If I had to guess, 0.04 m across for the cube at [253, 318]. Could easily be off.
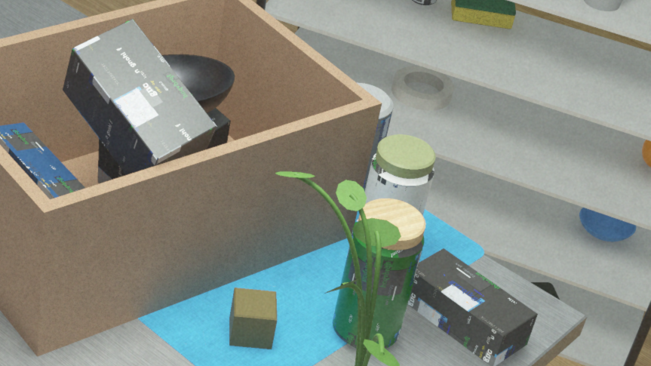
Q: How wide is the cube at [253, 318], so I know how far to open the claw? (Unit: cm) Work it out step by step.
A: Distance from the camera ~ 129.4 cm
Edges: (229, 316), (276, 320)
Size in pixels = sqrt((276 - 229)**2 + (320 - 316)**2) = 47 px
Focal length ~ 1390 px
Actual size = distance from the camera * size in pixels / focal length = 129.4 * 47 / 1390 = 4.4 cm
